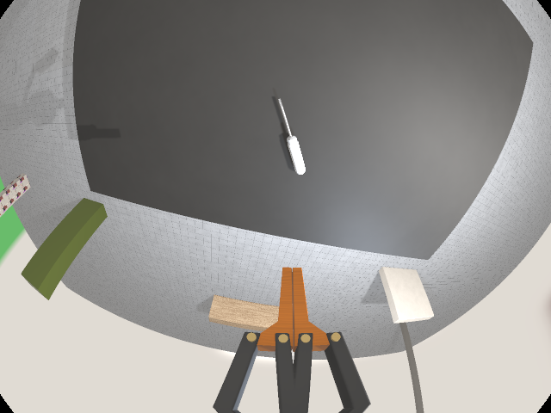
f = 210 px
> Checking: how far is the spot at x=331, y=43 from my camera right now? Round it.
About 20 cm.
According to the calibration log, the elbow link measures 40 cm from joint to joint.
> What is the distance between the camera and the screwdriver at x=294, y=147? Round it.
About 28 cm.
